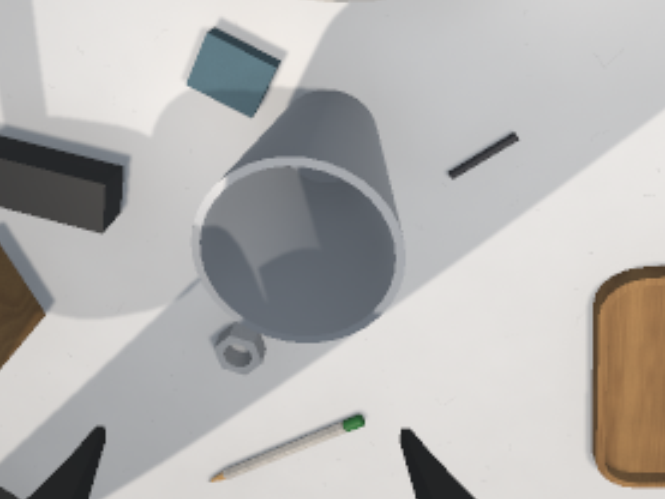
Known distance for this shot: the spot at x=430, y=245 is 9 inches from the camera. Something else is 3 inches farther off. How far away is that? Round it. 12 inches
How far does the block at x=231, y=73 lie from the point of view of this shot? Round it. About 8 inches
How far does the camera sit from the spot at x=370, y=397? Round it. About 11 inches
